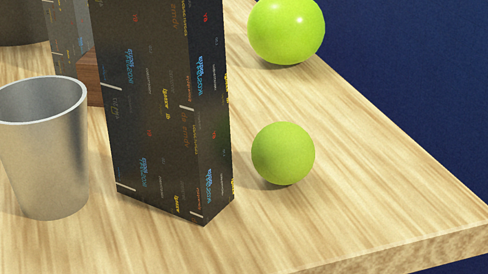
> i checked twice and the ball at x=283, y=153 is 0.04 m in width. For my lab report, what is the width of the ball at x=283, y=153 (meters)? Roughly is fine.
0.04 m.
